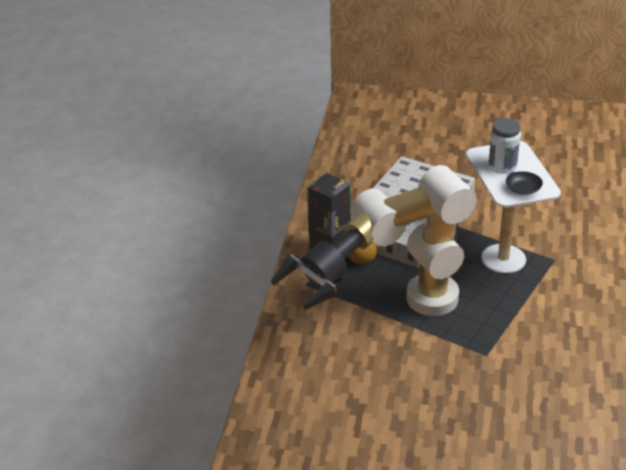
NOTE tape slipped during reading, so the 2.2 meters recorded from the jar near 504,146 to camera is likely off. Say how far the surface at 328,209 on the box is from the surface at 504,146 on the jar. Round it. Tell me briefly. Just about 0.4 meters.
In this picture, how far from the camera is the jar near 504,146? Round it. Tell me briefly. Maybe 2.5 meters.
